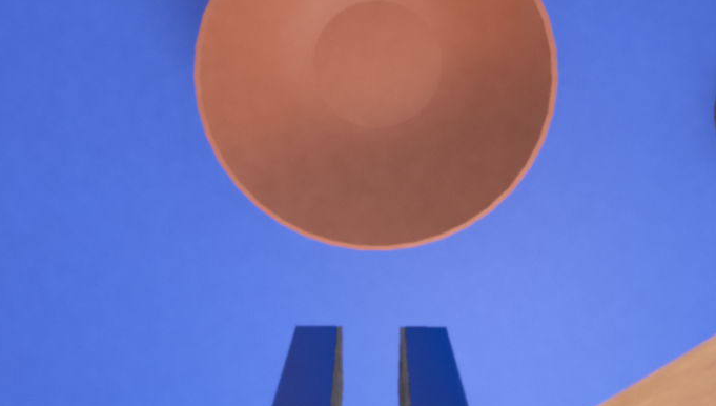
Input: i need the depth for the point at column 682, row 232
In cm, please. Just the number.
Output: 42.7
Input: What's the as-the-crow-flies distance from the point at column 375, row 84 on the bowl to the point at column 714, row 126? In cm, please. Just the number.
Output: 21.9
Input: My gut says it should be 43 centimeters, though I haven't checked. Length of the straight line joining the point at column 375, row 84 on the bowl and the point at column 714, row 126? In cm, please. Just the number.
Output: 21.9
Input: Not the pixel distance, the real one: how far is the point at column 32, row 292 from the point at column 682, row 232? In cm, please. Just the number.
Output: 47.6
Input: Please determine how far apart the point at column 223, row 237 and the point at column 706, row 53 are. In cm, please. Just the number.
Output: 33.8
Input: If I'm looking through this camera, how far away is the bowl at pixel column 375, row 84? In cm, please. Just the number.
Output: 38.7
